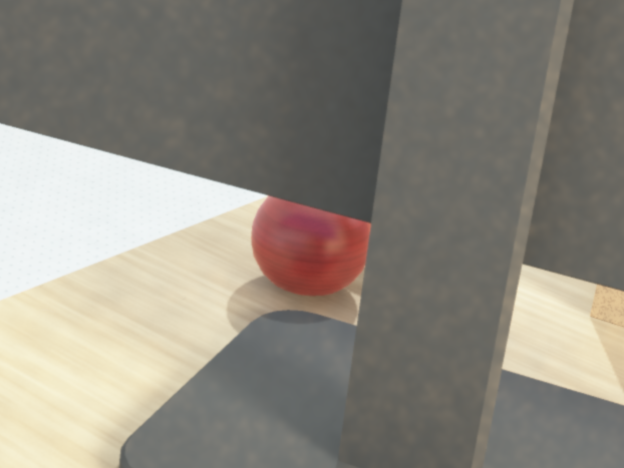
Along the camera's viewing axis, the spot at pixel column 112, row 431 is 552 mm out.
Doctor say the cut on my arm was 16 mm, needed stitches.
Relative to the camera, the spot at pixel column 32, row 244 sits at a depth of 2074 mm.
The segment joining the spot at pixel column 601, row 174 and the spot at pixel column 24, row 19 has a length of 252 mm.
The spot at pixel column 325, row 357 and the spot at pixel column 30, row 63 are 192 mm apart.
